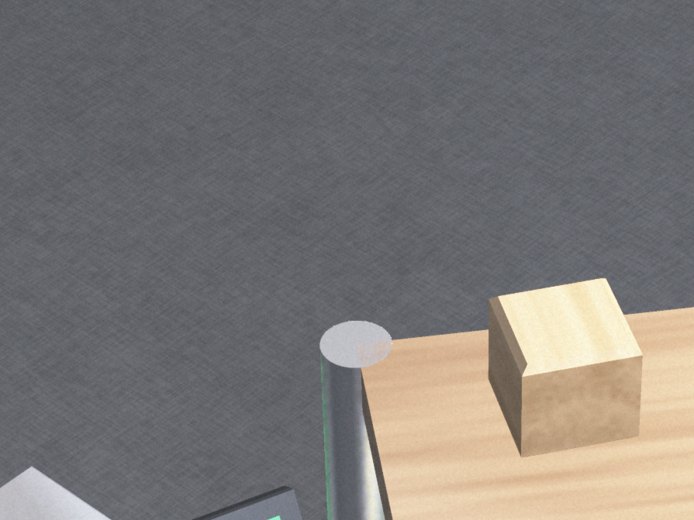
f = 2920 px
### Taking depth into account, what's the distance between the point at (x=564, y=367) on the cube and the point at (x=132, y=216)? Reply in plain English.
Straight-line distance, the point at (x=564, y=367) on the cube to the point at (x=132, y=216): 216.3 centimetres.

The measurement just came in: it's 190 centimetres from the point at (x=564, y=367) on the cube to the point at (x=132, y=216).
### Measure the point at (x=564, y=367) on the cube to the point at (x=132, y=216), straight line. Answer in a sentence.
The Euclidean distance from the point at (x=564, y=367) on the cube to the point at (x=132, y=216) measures 190 centimetres.

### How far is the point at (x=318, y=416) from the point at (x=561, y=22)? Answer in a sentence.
From the point at (x=318, y=416) to the point at (x=561, y=22) it is 54.9 centimetres.

